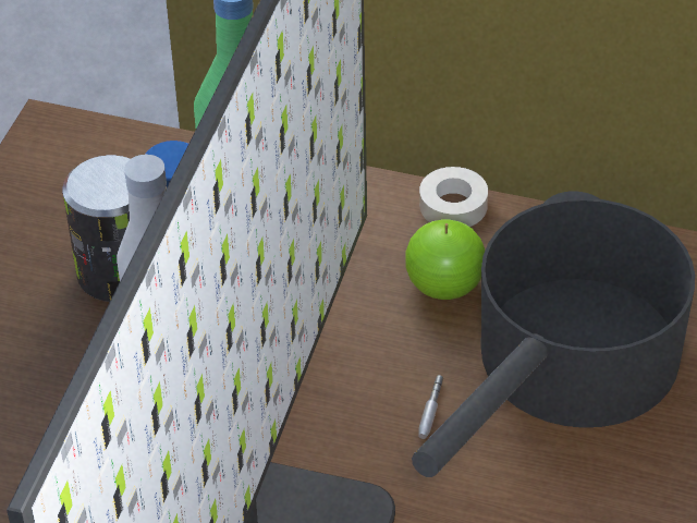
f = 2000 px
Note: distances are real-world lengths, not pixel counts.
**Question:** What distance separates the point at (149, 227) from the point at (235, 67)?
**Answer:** approximately 141 millimeters

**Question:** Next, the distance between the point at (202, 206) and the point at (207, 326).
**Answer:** approximately 93 millimeters

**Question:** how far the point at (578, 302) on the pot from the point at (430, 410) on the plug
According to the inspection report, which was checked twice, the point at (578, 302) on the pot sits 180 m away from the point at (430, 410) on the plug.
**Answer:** About 178 millimeters, going by the photo. Is 180 m a typo?

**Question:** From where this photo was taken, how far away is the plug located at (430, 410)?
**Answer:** approximately 1611 millimeters

